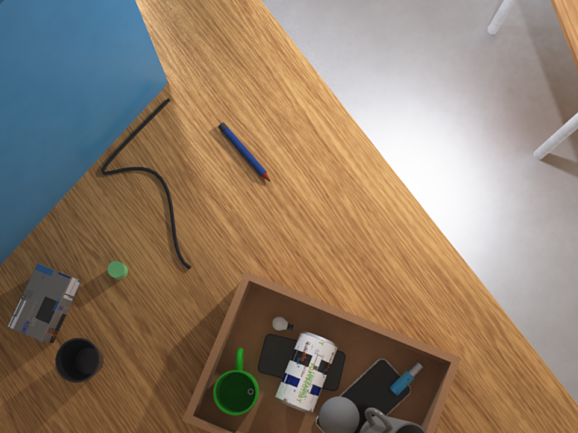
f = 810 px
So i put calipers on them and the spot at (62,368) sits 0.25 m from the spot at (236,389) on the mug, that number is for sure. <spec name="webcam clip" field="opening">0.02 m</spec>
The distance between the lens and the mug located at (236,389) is 1.19 m.
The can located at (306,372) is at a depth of 1.15 m.
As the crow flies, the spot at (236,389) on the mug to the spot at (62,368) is 0.25 m.
